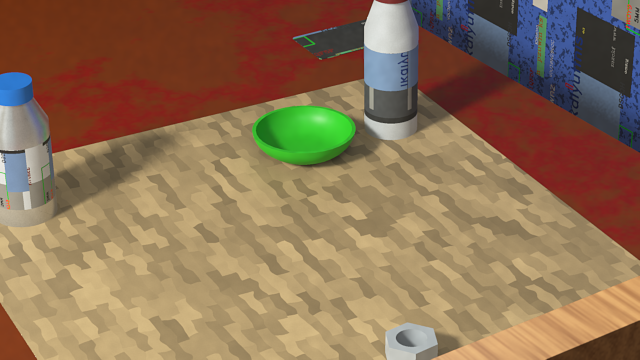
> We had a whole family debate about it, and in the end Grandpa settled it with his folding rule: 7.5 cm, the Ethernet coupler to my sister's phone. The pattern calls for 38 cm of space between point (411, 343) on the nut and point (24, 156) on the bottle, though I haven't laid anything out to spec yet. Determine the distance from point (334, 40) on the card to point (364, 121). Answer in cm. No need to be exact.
18 cm.
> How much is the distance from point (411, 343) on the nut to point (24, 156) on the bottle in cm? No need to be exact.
33 cm.
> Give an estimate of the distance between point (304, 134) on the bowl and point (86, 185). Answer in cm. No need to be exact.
19 cm.
